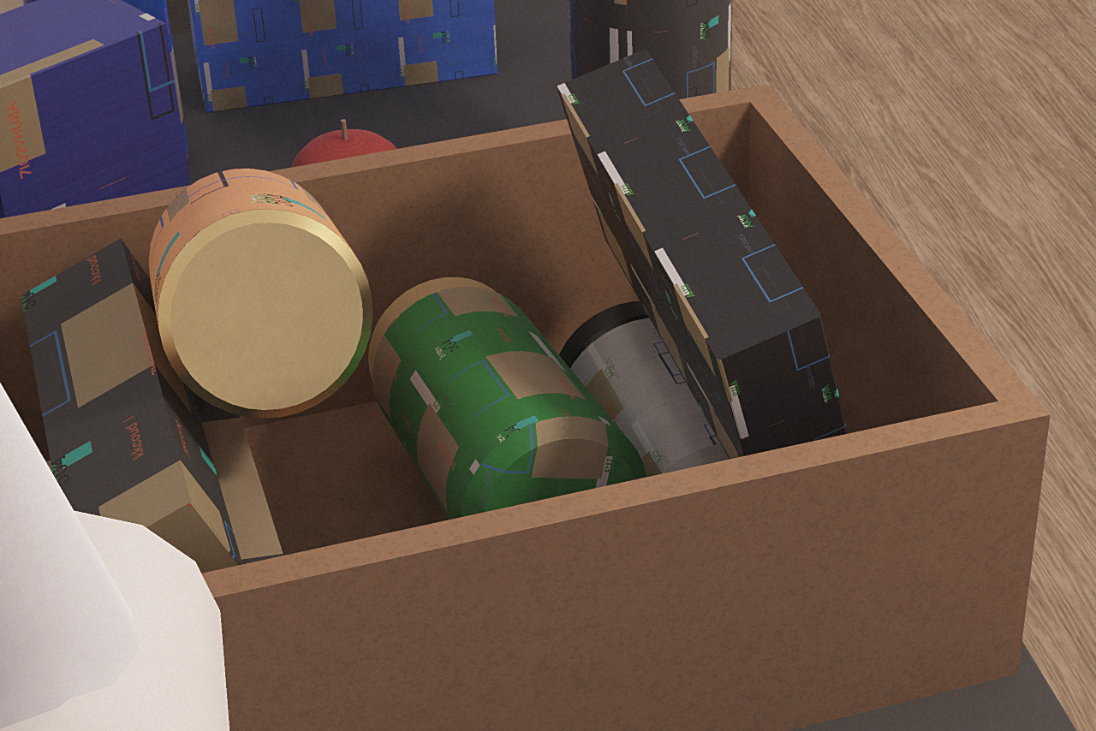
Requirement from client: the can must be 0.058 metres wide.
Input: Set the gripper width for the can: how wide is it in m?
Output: 0.072 metres.
